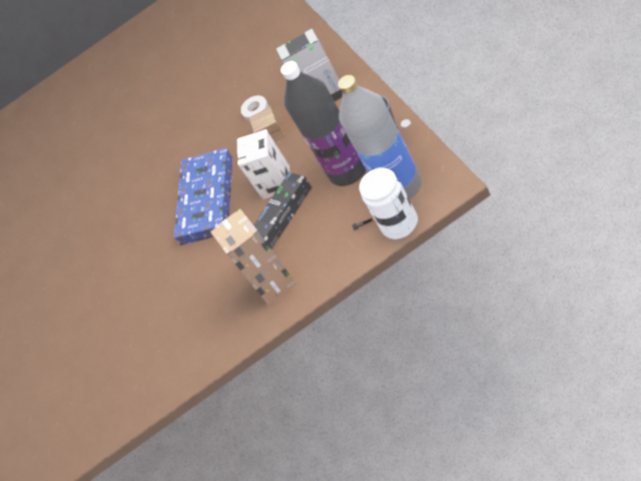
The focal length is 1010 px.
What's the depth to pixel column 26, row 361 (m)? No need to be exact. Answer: 2.1m
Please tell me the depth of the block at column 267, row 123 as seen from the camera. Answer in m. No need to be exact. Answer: 2.2m
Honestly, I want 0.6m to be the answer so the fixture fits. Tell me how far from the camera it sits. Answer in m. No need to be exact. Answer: 2.2m
